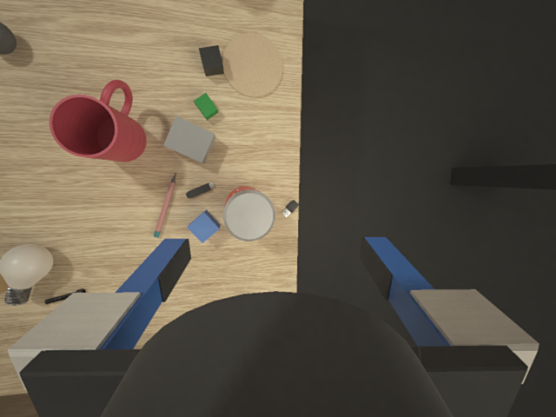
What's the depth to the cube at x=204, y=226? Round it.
Approx. 0.39 m
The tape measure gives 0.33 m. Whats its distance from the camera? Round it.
0.33 m
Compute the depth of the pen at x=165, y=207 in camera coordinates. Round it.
Approx. 0.34 m
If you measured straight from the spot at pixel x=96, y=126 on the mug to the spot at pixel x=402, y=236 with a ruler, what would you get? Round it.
Approx. 1.12 m
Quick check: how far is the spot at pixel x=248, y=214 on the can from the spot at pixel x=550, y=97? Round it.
Approx. 1.61 m
